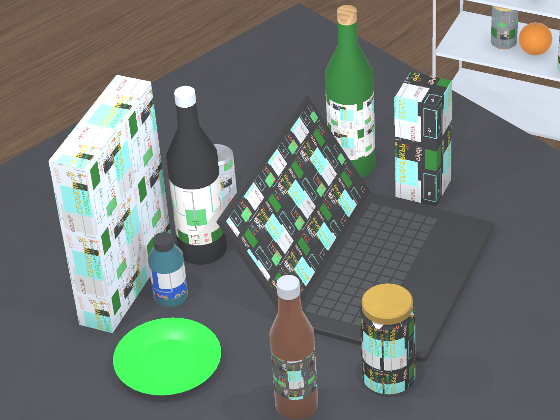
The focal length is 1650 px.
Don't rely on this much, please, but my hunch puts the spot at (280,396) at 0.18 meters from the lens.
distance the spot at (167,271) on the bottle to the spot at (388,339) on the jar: 0.38 meters
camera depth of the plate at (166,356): 2.39 meters
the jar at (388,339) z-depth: 2.23 meters
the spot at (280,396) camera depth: 2.26 meters
